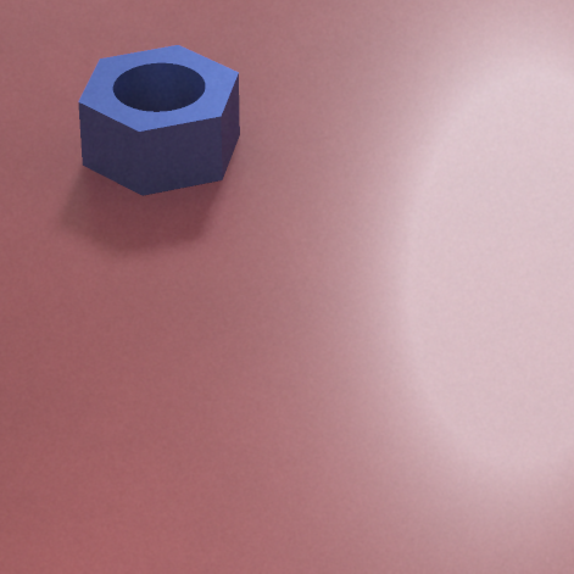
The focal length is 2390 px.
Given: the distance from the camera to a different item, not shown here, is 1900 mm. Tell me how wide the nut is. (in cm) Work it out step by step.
Distance from the camera ≈ 63.5 cm
Endpoints: (81, 125), (239, 115)
Apparent span = sqrt((239 - 81)^2 + (125 - 115)^2) = 158 px
Physical span = distance from the camera * apparent span / focal length = 63.5 * 158 / 2390 = 4.2 cm
